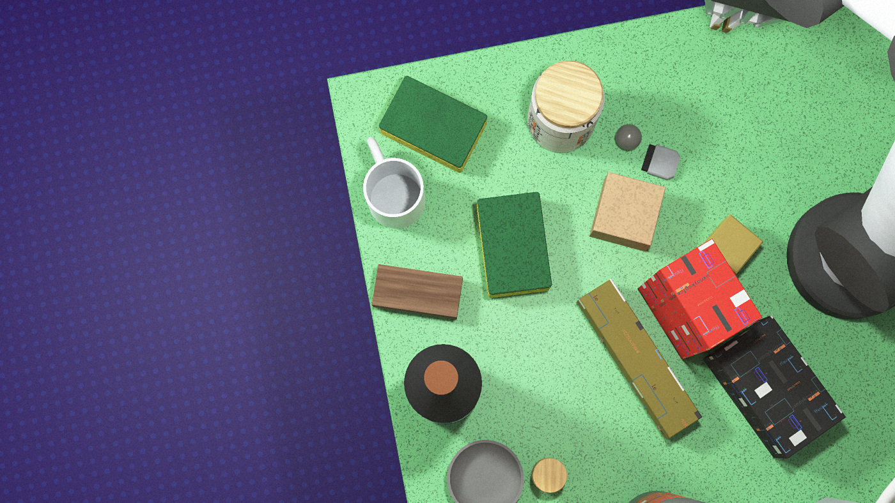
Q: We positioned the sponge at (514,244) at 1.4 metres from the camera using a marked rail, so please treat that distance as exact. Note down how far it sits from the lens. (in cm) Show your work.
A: Depth = 140.0 cm (given)
There's nothing to calculate: the depth is 140.0 cm.
